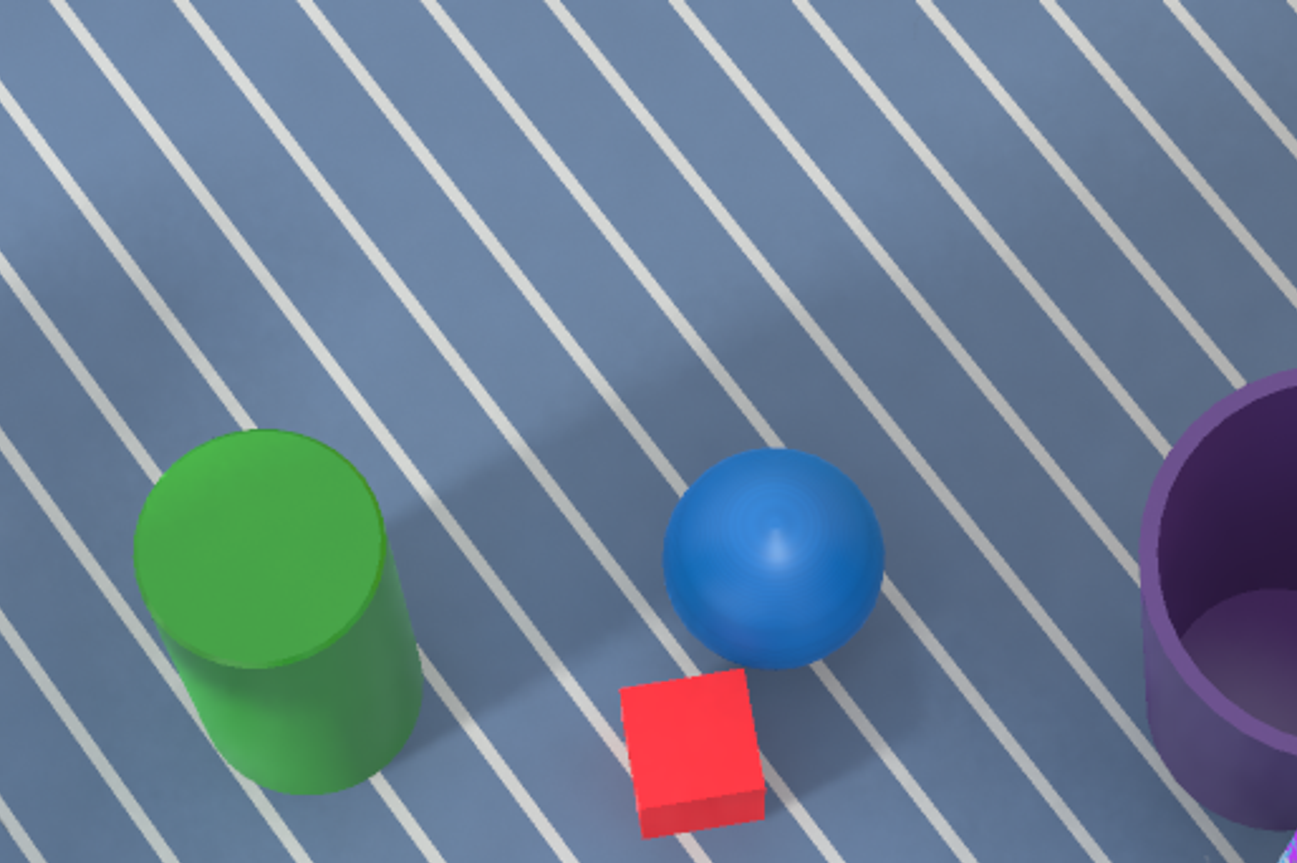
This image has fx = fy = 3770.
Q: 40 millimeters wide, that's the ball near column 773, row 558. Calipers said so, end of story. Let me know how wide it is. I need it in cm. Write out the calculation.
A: Actual size ≈ 4.0 cm (from the question)
There's nothing to calculate: the width is 4.0 cm.
